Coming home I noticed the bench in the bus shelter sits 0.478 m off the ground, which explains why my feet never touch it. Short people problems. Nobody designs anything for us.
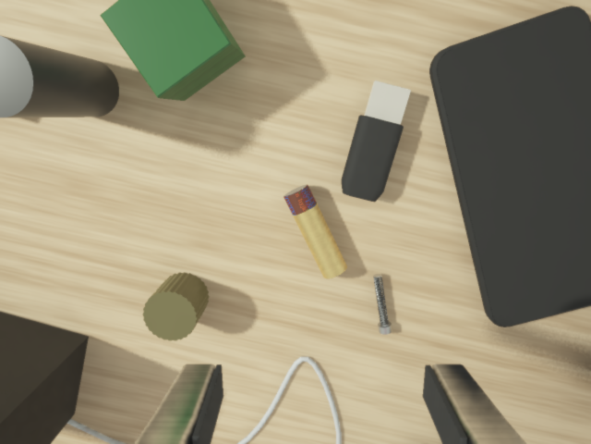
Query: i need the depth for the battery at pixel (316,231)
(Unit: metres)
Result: 0.212 m
